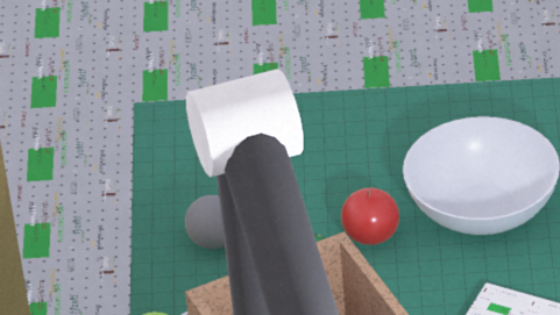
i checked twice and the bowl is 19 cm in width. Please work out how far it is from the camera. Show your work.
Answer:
Actual size ≈ 19.0 cm, as given
Edges: (404, 176), (558, 176)
Apparent size = 558 - 404 = 154 px
Focal length ≈ 3270 px
Distance = focal length * actual size / apparent size = 3270 * 19.0 / 154 = 403.4 cm
